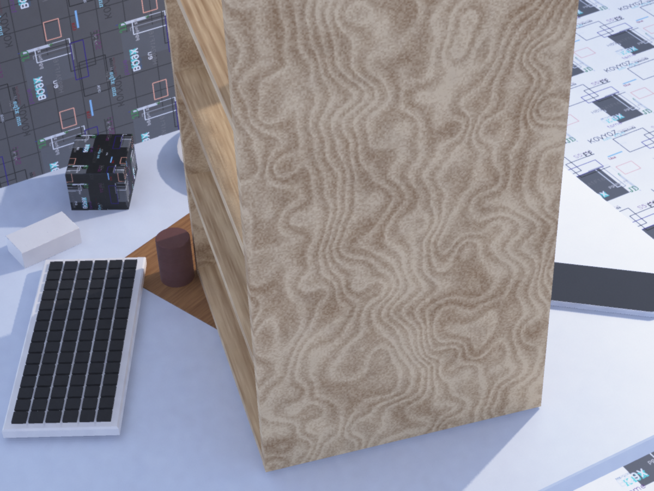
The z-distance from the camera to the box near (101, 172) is 1.82 m.
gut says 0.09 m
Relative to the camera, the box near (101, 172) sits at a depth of 1.82 m.
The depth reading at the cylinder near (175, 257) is 1.69 m.
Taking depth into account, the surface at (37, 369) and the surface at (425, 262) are 0.51 m apart.
